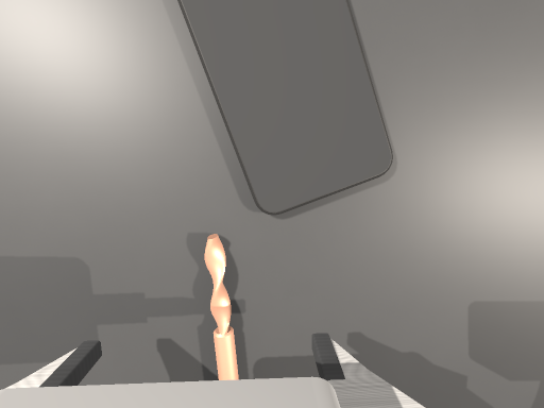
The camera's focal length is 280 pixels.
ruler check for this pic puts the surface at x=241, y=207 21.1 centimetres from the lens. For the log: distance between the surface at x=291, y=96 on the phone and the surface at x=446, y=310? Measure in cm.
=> 21.1 centimetres
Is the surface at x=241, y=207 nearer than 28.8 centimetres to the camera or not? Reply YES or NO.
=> YES
